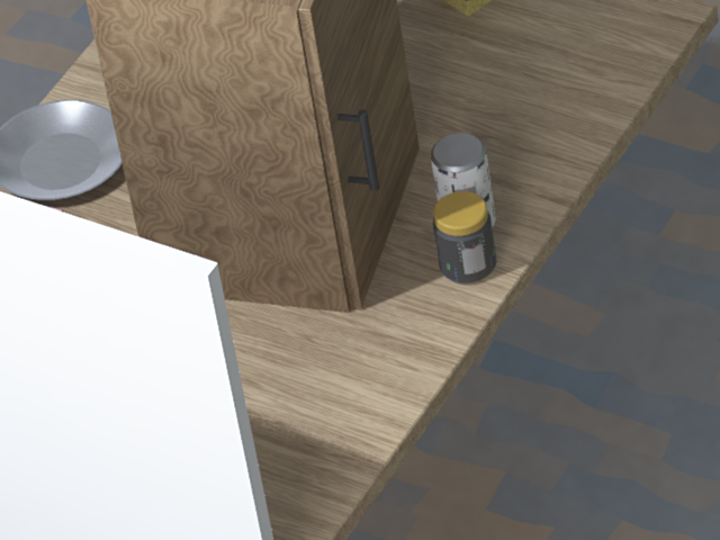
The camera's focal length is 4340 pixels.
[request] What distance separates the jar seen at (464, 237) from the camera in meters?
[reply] 5.1 m
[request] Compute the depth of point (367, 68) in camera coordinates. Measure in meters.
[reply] 5.1 m
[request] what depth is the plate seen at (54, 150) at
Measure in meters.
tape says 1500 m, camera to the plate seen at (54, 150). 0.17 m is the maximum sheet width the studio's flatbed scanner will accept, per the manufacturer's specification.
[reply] That 1500 m doesn't fit this picture. I'd estimate 5.4 m.
